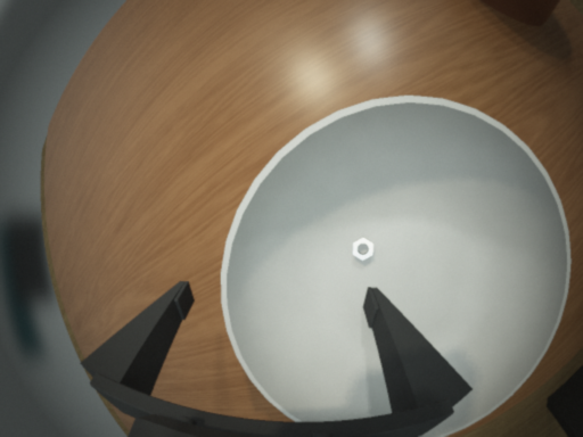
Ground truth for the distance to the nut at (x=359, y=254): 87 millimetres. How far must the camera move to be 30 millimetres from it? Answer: 57 millimetres
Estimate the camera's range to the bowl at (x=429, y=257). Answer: 82 millimetres
